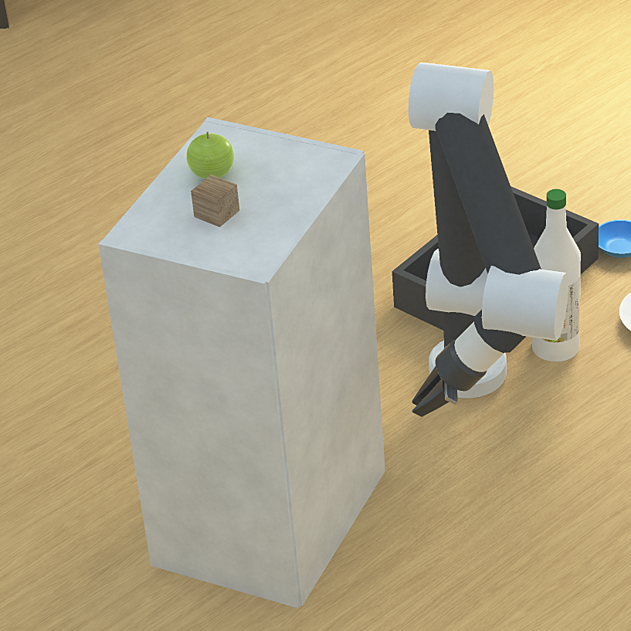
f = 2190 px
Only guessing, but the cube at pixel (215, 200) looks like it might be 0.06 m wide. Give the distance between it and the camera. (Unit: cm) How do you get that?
True span: about 6.8 cm
Endpoints: (191, 191), (239, 209)
Apparent span = sqrt((239 - 191)^2 + (209 - 191)^2) = 51 px
Depth = focal length * true span / apparent span = 2190 * 6.8 / 51 = 292.0 cm
